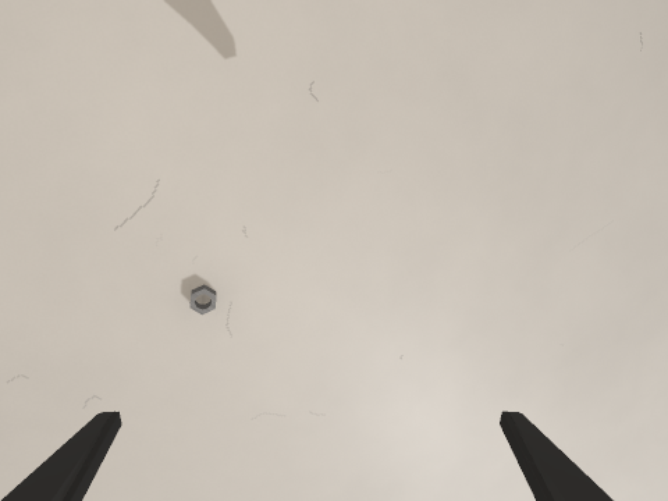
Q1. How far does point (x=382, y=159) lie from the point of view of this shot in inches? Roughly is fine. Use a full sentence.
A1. The camera sees point (x=382, y=159) at a depth of 7 in.

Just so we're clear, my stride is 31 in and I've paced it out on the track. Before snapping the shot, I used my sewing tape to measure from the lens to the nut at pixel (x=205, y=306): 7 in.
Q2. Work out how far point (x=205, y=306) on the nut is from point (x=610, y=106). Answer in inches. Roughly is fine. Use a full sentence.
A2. The direct distance between point (x=205, y=306) on the nut and point (x=610, y=106) works out to 8 in.

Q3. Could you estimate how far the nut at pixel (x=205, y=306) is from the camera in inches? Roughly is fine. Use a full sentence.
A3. Seen from the camera, the nut at pixel (x=205, y=306) lies at a depth of 7 in.

